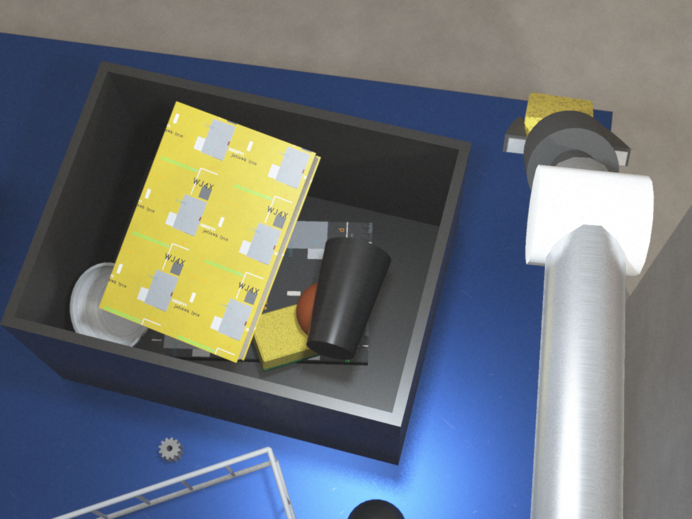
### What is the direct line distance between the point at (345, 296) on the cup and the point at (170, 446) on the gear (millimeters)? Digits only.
285

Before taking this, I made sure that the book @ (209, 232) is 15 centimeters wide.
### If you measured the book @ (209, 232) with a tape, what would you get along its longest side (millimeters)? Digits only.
213

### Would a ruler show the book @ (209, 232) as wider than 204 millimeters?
No

